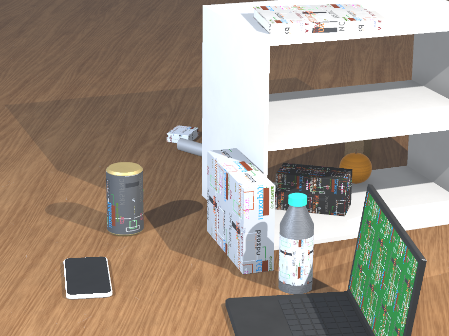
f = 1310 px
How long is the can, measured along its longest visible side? Roughly 0.4 ft.
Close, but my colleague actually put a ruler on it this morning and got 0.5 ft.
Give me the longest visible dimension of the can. 0.5 ft.
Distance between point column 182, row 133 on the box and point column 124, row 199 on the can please Roughly 2.1 ft.
